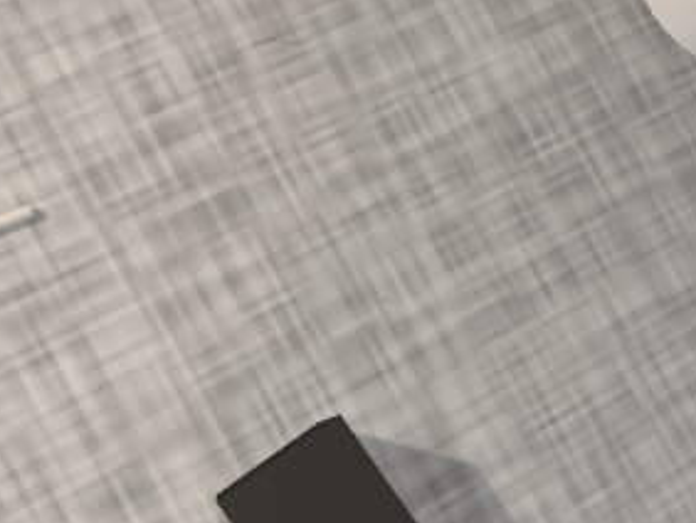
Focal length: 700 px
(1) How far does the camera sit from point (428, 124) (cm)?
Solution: 24.4 centimetres
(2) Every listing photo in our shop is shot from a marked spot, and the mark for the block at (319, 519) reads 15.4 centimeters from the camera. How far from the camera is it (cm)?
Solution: 15.4 centimetres
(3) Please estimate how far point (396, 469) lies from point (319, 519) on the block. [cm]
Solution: 4.6 centimetres
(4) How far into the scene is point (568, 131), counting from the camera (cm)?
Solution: 23.7 centimetres
